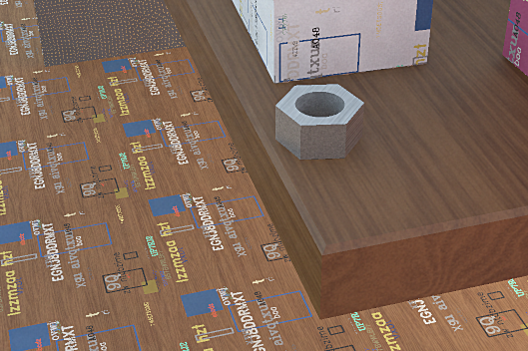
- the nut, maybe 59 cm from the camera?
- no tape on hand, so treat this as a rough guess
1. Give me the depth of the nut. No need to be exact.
32 cm
